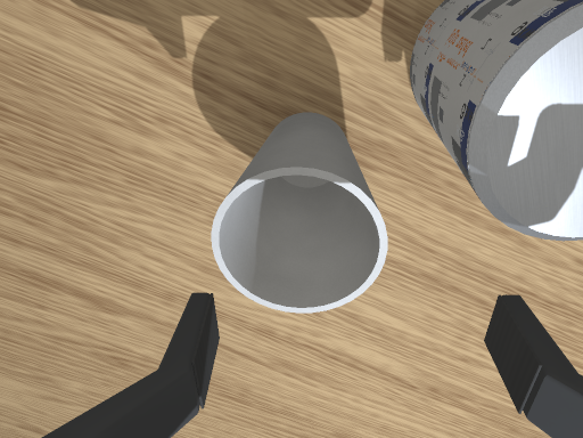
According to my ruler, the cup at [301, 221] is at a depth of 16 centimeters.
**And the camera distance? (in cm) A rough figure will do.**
16 centimeters

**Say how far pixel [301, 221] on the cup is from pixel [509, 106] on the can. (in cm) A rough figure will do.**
approx. 9 centimeters

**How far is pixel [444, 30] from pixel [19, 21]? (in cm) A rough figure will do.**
approx. 15 centimeters

